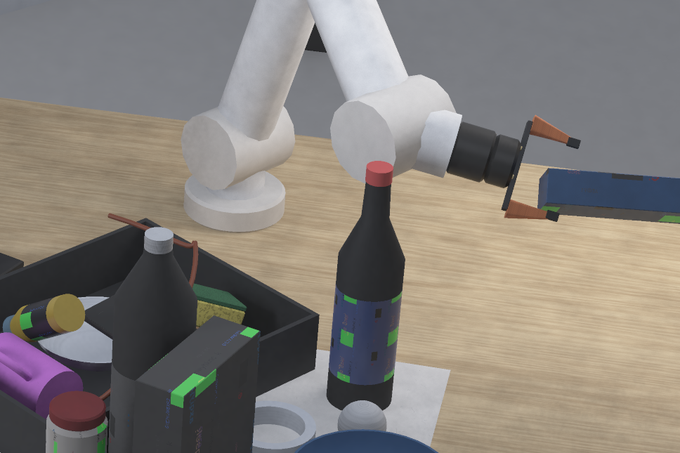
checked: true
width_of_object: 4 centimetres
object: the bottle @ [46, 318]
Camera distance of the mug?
Depth: 291 centimetres.
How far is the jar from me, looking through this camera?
The camera is 271 centimetres from the jar.
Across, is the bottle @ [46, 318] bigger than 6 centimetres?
No.
